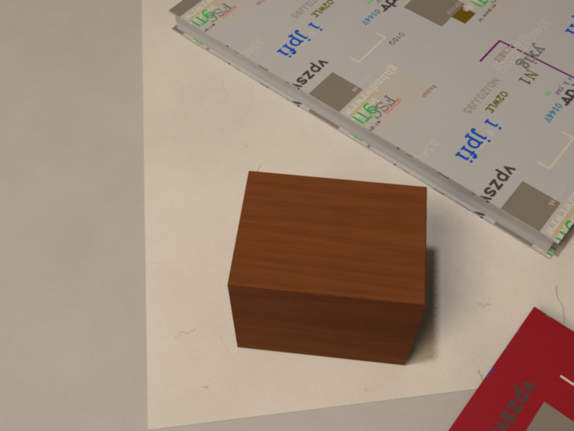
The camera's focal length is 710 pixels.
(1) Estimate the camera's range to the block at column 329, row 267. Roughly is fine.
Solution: about 21 cm
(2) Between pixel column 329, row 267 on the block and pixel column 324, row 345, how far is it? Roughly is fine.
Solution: about 4 cm
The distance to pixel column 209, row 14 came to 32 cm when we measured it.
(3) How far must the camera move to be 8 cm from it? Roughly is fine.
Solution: 24 cm
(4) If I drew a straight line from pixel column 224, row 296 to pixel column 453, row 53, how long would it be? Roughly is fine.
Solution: about 15 cm
